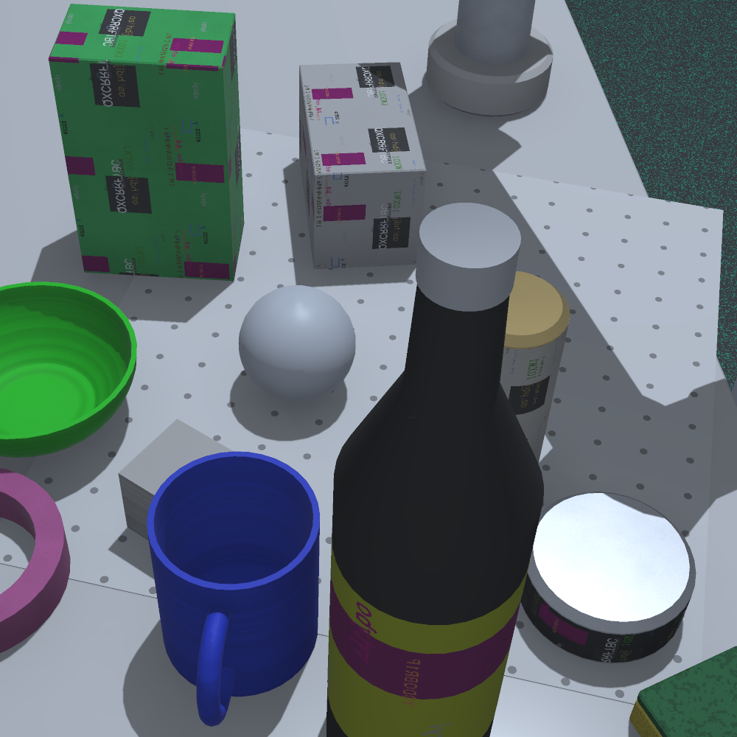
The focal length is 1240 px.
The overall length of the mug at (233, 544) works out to 11.6 cm.
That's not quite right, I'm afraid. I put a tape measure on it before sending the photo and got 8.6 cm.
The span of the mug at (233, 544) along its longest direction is 8.6 cm.
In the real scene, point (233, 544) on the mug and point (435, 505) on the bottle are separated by 17.3 cm, point to point.
